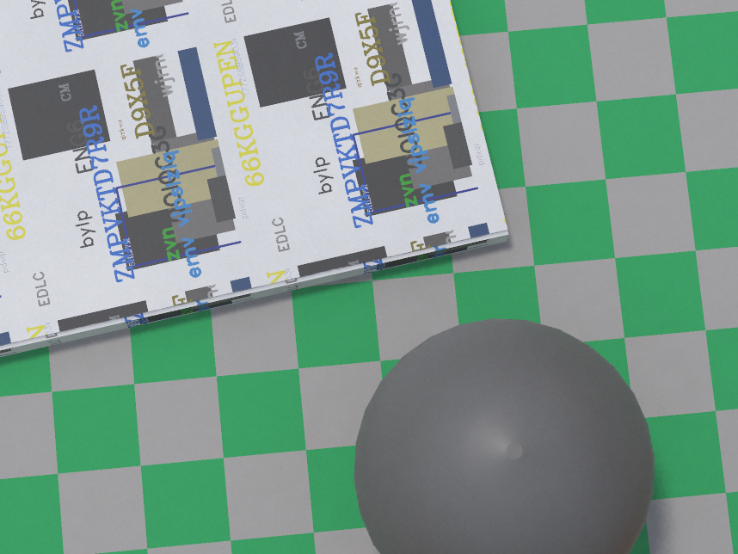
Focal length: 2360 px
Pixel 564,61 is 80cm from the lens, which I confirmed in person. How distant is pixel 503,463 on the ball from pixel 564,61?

17.6cm

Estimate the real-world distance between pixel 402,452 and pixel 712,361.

13.8cm

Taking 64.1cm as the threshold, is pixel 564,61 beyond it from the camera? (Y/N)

Y

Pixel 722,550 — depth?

76.9cm

